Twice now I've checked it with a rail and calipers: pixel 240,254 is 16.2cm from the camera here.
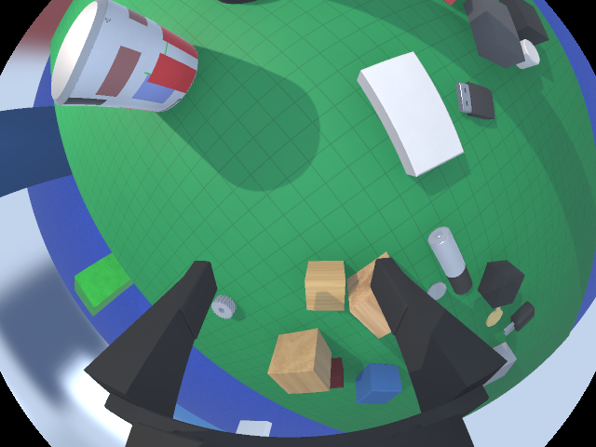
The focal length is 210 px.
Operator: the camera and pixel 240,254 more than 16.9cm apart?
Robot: No.
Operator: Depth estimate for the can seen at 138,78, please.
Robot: Approximately 7.4cm.
